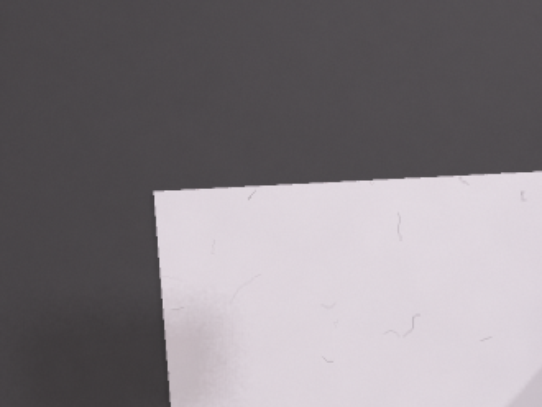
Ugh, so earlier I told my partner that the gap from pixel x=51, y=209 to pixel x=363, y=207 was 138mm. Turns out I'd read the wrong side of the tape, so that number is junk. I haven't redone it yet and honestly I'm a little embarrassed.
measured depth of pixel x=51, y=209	259mm
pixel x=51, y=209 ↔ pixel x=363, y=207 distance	105mm
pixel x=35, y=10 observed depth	255mm
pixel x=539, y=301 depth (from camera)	250mm
